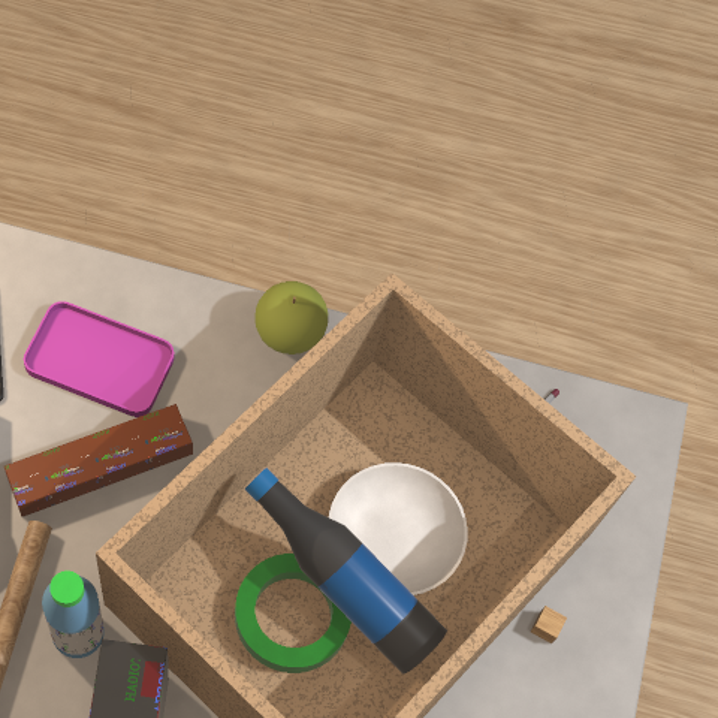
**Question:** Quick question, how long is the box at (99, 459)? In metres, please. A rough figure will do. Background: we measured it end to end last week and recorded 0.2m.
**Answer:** It's 0.2m.

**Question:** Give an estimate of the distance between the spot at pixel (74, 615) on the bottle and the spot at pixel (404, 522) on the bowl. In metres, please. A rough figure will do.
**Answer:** It comes to 0.4m.

